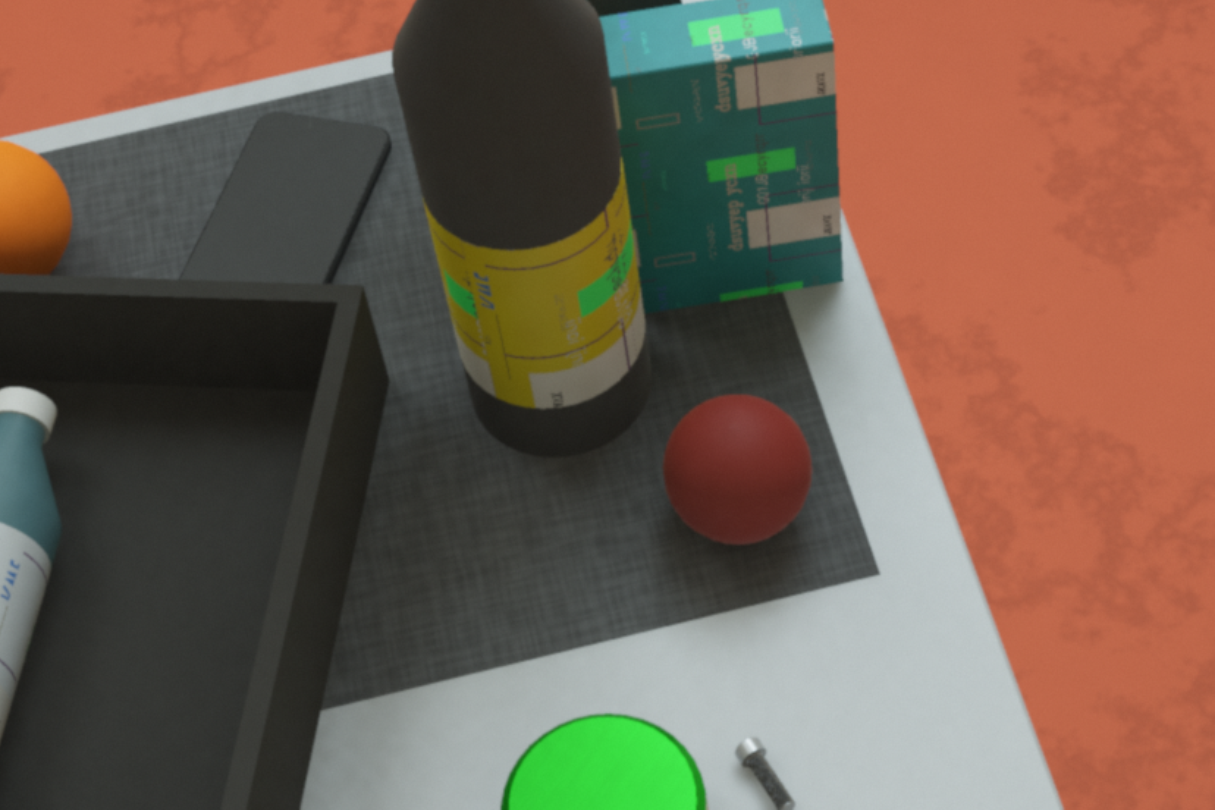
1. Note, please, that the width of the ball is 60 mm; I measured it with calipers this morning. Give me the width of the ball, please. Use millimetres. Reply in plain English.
60 mm
